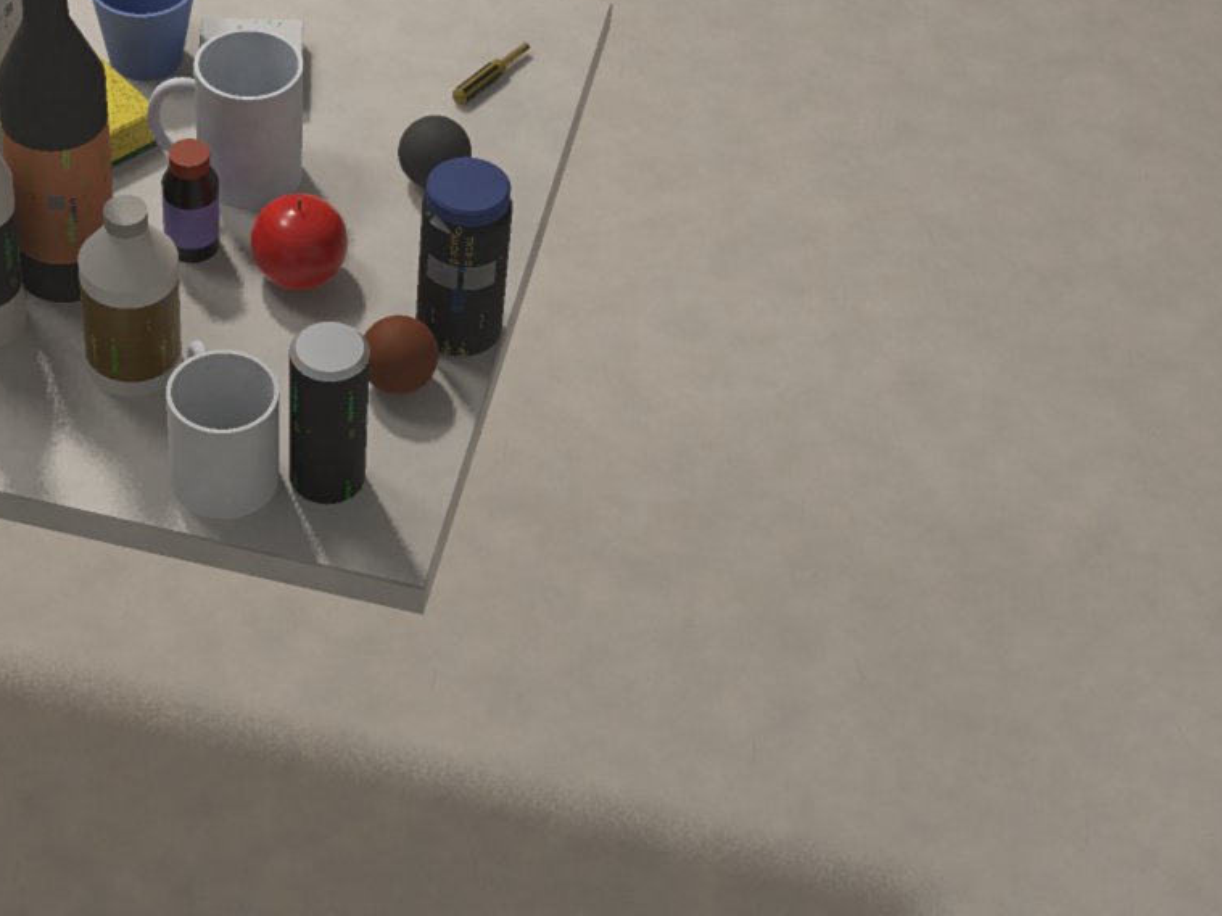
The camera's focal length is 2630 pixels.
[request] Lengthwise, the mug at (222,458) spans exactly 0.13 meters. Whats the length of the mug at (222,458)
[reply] 0.13 meters.
